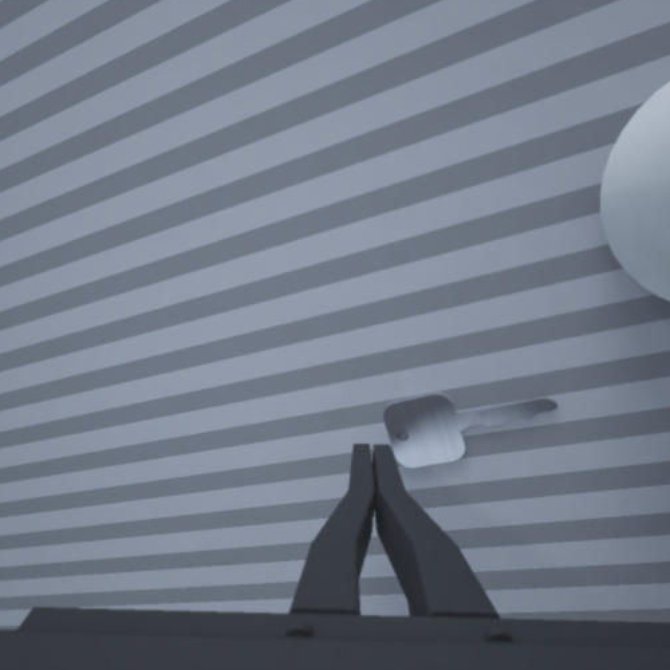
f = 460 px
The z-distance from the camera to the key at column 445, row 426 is 15 cm.
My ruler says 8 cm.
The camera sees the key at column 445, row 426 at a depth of 8 cm.
